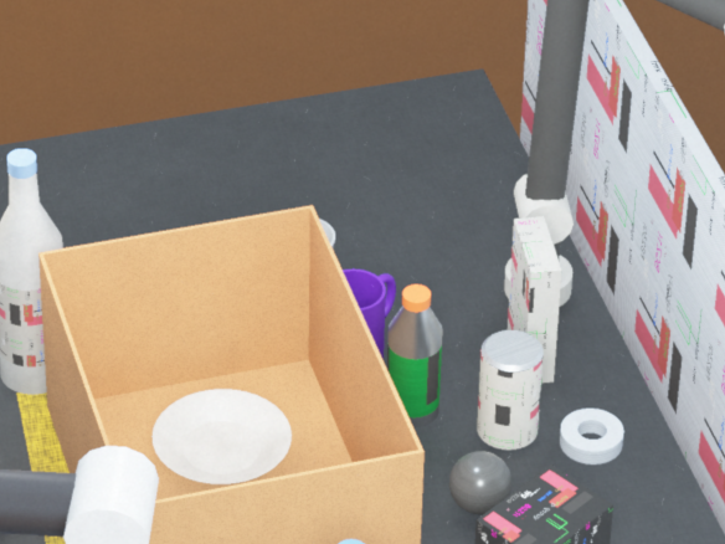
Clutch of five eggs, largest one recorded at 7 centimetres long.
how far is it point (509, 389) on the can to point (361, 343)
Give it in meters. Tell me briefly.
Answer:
Around 0.19 m, point to point.
